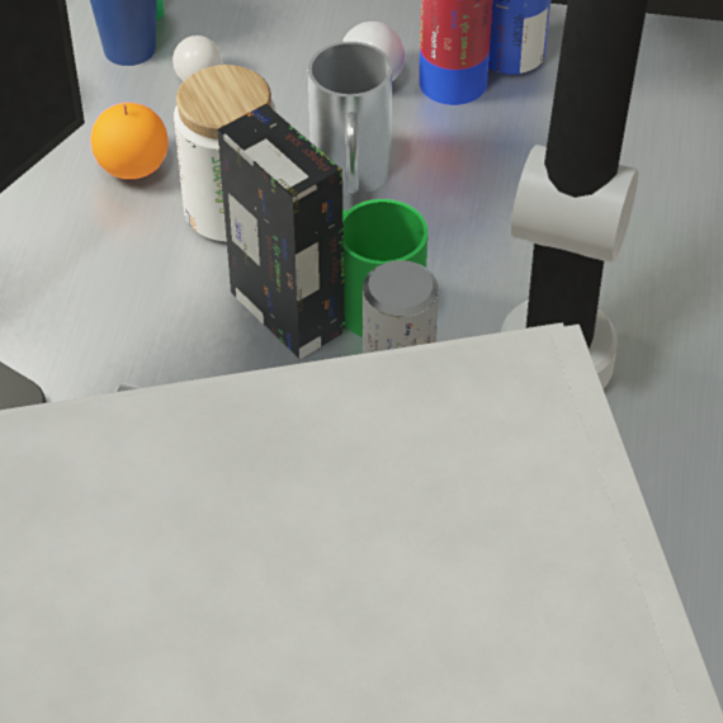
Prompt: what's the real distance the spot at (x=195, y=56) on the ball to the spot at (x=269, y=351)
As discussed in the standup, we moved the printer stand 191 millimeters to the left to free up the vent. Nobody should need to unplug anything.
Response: Measured point to point, the spot at (x=195, y=56) on the ball and the spot at (x=269, y=351) are 313 millimeters apart.

